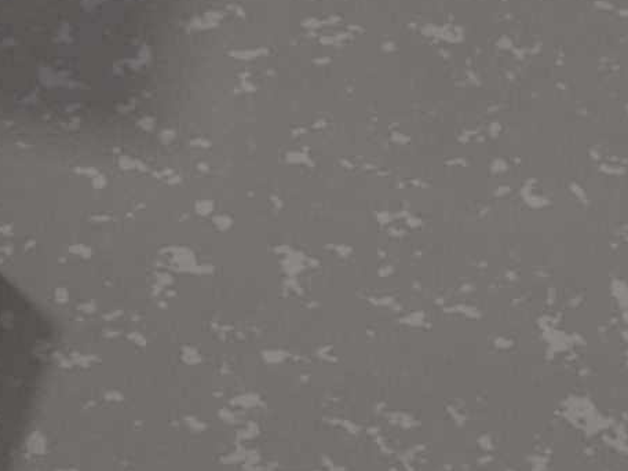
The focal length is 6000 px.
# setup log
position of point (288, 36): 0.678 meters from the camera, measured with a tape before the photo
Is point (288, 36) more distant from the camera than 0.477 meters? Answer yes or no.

Yes.

